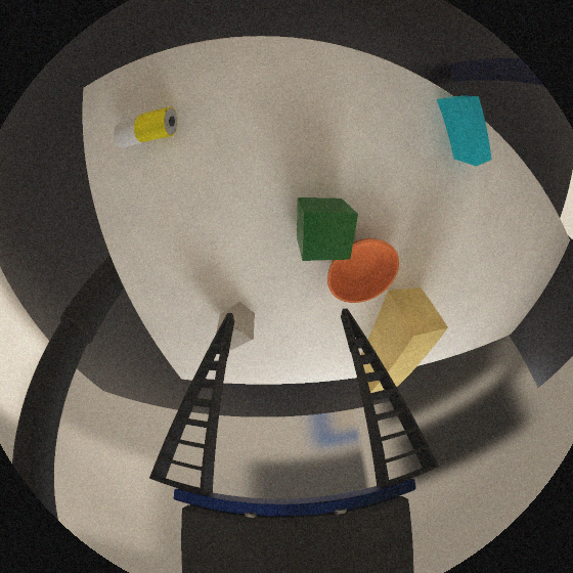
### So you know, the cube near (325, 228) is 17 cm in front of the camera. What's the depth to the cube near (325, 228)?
17 cm.

